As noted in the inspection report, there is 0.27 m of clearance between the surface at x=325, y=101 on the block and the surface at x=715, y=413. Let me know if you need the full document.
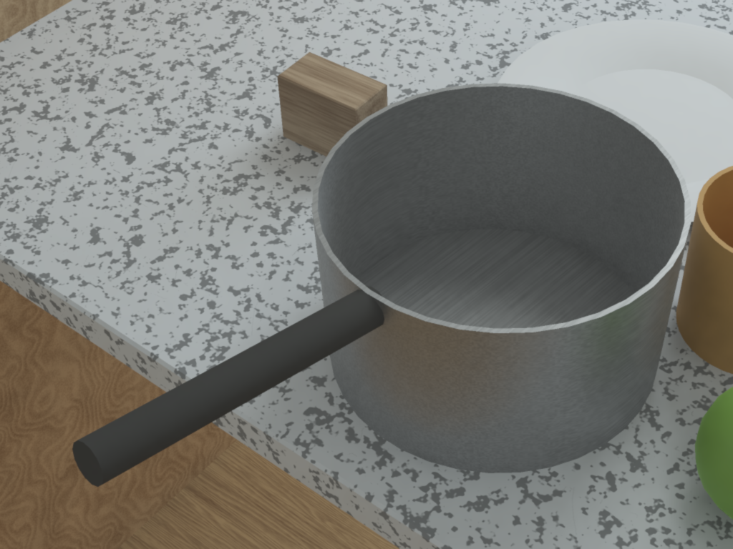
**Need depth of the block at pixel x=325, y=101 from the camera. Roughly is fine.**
That's 0.67 m.

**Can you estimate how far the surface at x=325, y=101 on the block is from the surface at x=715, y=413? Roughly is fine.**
0.27 m

